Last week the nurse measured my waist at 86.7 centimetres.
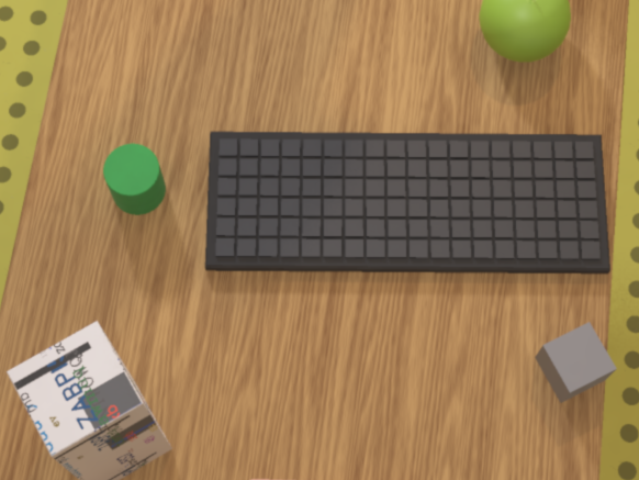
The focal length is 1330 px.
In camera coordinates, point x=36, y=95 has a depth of 225.8 centimetres.
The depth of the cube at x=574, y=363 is 111.3 centimetres.
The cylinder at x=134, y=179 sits 115.6 centimetres from the camera.
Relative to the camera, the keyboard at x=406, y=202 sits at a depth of 119 centimetres.
